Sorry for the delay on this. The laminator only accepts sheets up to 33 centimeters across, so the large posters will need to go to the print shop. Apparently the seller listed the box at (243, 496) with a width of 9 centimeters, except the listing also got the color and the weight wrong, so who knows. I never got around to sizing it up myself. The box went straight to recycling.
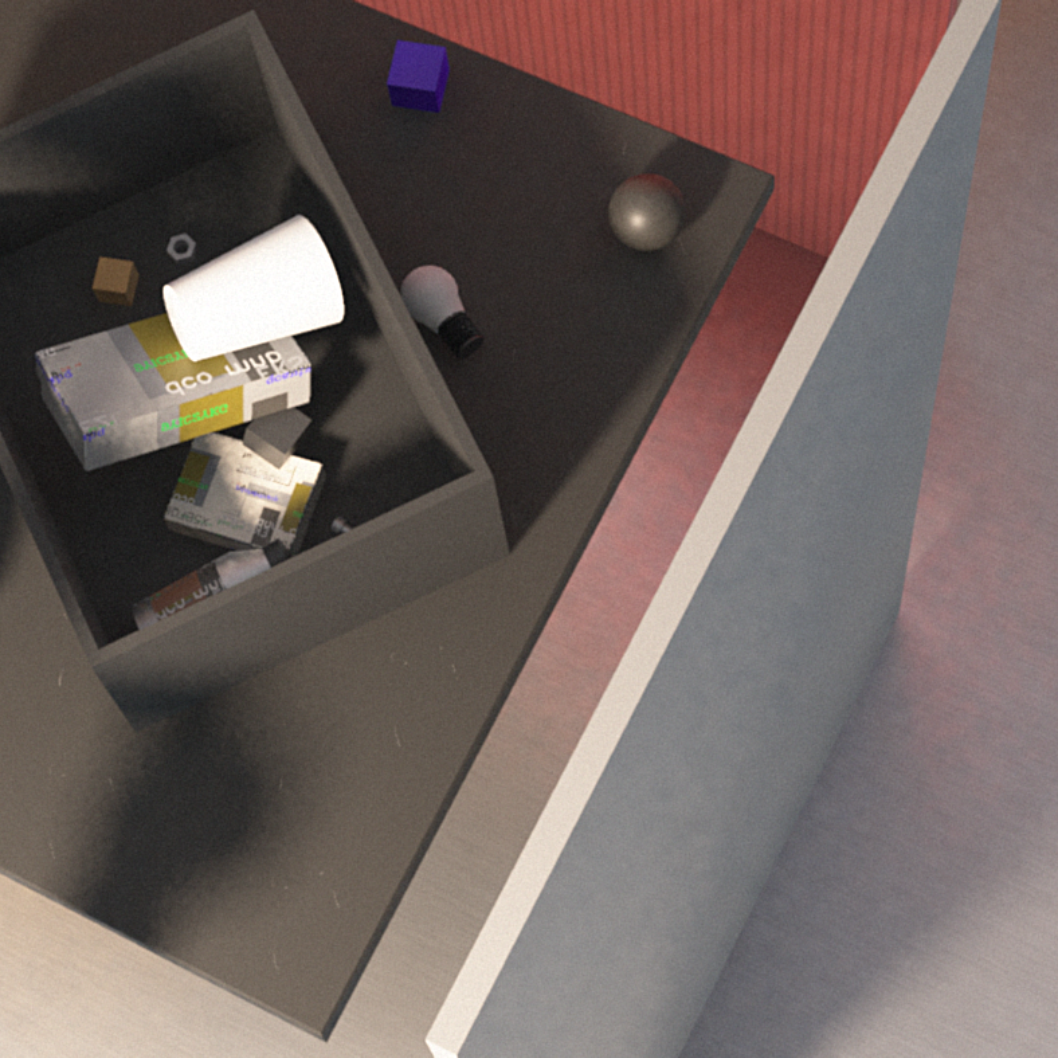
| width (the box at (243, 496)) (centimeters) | 7 |
